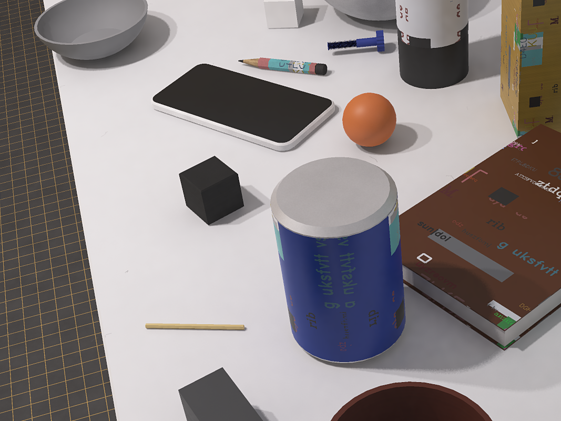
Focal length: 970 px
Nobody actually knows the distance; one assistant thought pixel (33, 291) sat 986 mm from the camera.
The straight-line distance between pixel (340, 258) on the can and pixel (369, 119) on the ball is 232 mm.
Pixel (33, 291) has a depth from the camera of 1928 mm.
